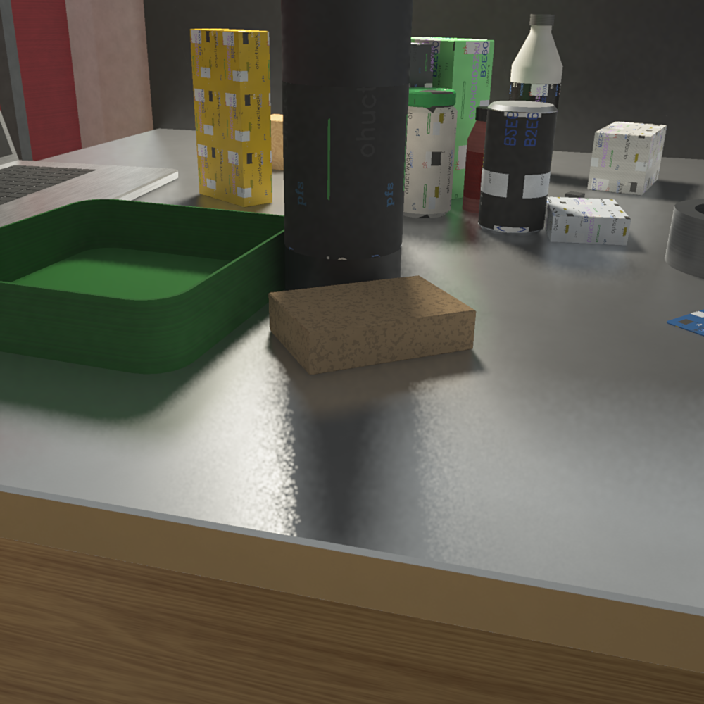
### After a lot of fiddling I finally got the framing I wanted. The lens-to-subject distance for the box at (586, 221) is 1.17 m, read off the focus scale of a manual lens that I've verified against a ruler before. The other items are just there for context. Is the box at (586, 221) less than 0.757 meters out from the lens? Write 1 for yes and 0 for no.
0

